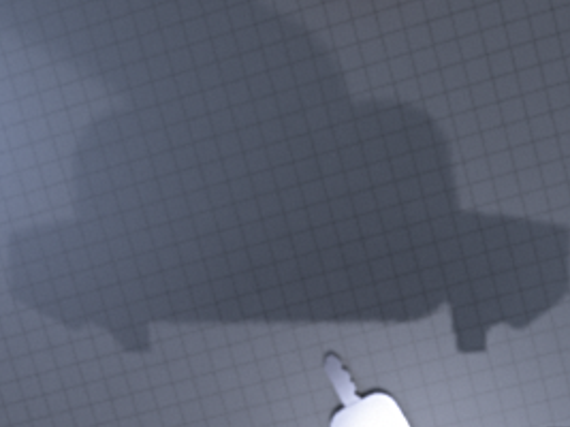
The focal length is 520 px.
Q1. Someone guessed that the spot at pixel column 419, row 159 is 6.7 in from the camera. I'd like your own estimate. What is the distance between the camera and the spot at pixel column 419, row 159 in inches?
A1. 7.1 in

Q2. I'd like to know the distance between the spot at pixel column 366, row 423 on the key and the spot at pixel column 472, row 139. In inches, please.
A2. 4.1 in

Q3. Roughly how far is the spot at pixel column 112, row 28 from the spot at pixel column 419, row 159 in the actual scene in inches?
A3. 4.6 in

